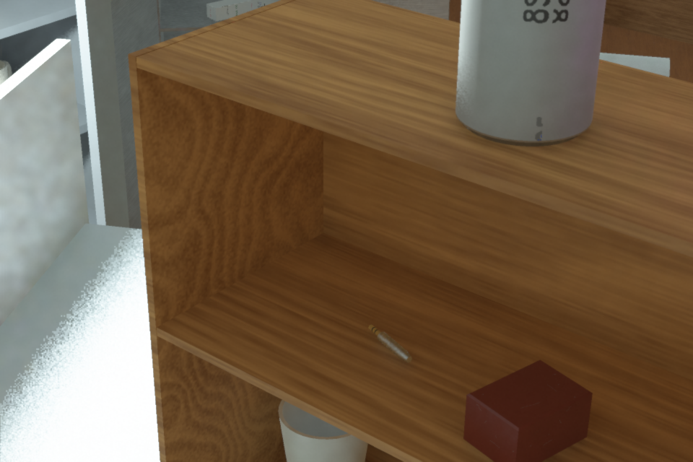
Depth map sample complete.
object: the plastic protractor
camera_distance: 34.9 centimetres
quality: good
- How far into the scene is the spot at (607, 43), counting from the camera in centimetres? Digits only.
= 486.1
